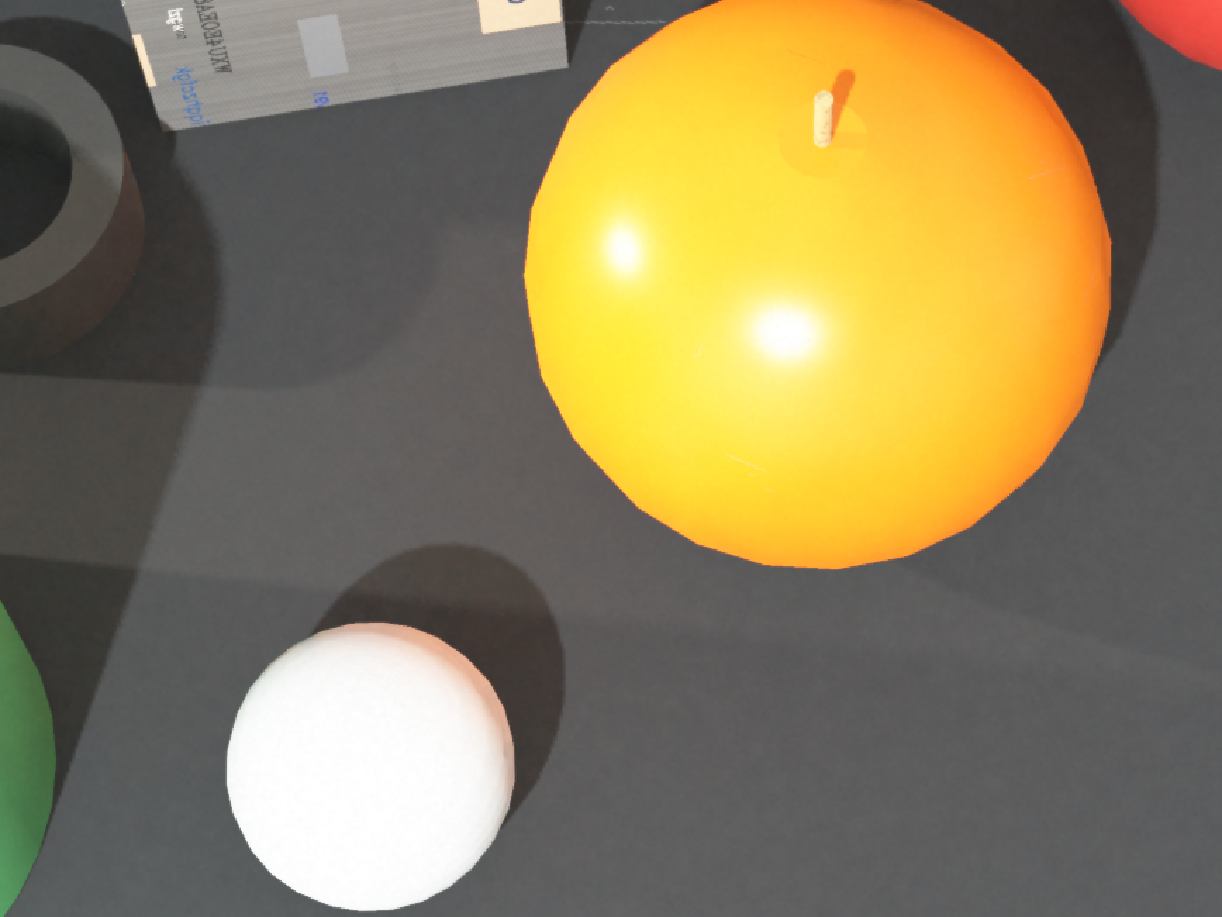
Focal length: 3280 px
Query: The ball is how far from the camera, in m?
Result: 0.437 meters
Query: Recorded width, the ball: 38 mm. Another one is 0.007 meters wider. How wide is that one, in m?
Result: 0.045 meters
